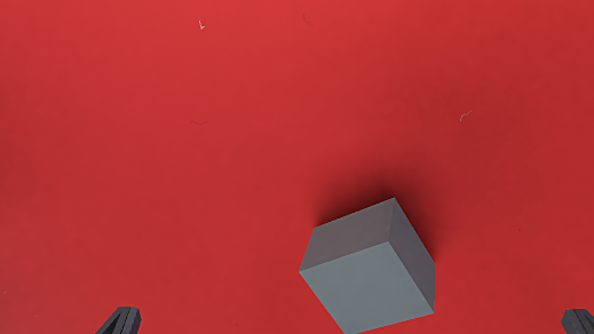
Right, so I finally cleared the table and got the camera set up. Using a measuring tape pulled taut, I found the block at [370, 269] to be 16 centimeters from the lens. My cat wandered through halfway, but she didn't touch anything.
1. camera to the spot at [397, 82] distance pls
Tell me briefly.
The camera sees the spot at [397, 82] at a depth of 15.3 centimeters.
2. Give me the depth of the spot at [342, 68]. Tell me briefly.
The z-distance from the camera to the spot at [342, 68] is 15.5 centimeters.
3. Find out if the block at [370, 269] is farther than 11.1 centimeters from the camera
yes
